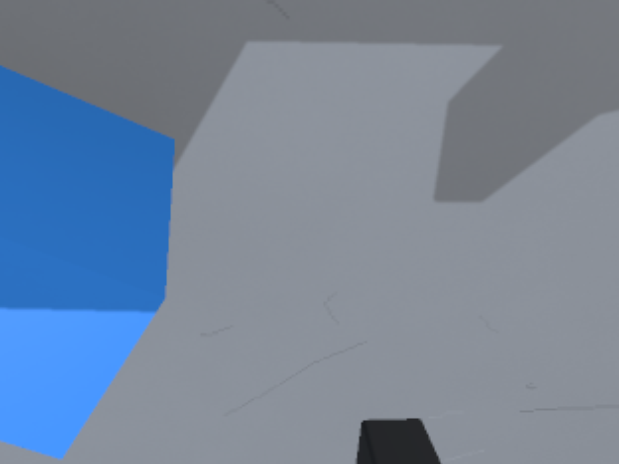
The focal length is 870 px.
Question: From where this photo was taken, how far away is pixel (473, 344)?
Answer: About 16.2 centimetres

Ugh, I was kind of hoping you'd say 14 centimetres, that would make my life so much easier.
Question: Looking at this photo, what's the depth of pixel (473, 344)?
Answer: About 16.2 centimetres

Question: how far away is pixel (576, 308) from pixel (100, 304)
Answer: About 9.1 centimetres

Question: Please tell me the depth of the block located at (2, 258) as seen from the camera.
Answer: About 9.6 centimetres

